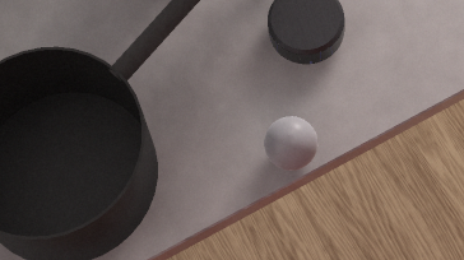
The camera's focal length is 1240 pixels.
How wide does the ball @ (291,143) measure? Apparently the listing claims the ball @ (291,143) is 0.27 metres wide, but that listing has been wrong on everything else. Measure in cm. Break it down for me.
Distance from the camera ≈ 128.1 cm
Edge pixels: (264, 143), (316, 143)
Span in the image = 316 − 264 = 52 px
Actual span = distance from the camera × span in the image / focal length = 128.1 × 52 / 1240 = 5.4 cm
